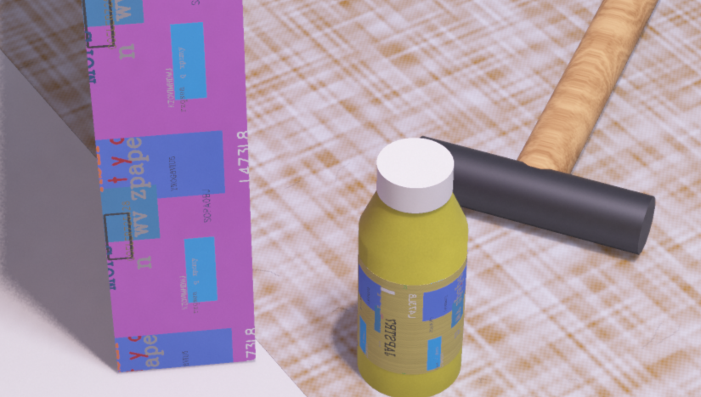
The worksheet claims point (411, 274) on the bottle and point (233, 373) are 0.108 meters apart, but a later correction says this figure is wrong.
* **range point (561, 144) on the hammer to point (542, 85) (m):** 0.077
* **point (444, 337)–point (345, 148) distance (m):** 0.166
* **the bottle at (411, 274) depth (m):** 0.851
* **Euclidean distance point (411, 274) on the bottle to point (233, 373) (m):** 0.104
